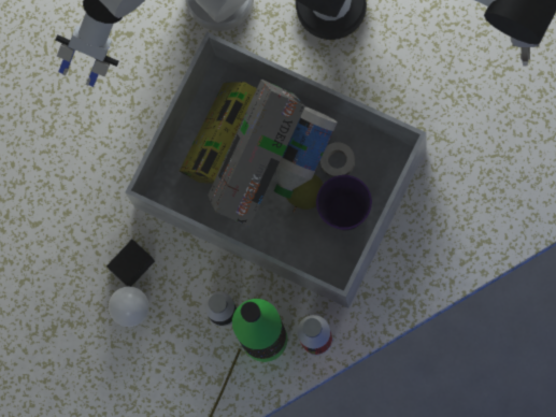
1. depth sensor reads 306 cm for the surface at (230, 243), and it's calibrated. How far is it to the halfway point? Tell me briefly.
It works out to 153 cm.
